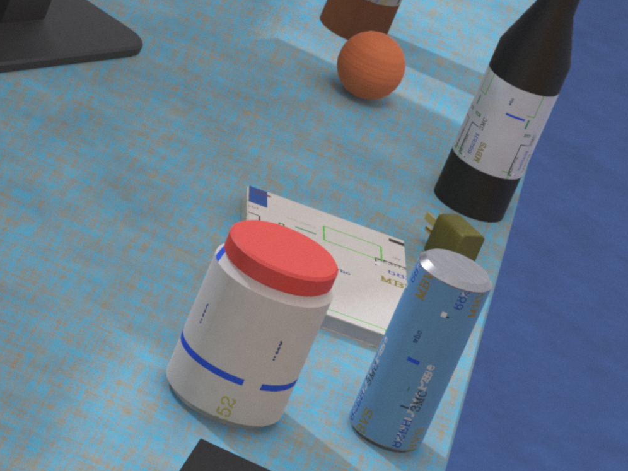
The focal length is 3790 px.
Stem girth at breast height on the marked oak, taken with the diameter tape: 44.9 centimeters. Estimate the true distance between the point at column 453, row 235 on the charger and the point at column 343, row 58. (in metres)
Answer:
From the point at column 453, row 235 on the charger to the point at column 343, row 58 it is 0.3 m.
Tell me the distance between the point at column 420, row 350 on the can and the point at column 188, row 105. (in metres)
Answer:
The point at column 420, row 350 on the can and the point at column 188, row 105 are 0.52 m apart.
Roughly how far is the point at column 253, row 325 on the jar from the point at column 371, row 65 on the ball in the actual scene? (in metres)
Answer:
Straight-line distance, the point at column 253, row 325 on the jar to the point at column 371, row 65 on the ball: 0.69 m.
